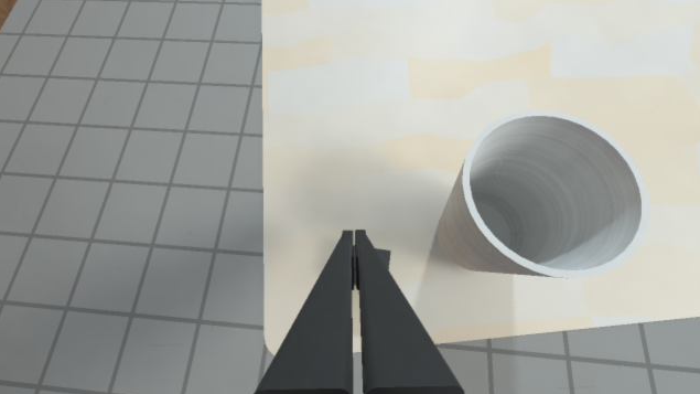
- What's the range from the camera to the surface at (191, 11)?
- Roughly 302 mm
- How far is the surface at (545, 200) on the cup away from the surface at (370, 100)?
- Roughly 151 mm
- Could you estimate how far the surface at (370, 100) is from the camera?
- Roughly 259 mm
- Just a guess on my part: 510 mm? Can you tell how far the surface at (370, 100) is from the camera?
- Roughly 259 mm
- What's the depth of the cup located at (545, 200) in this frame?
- Roughly 178 mm
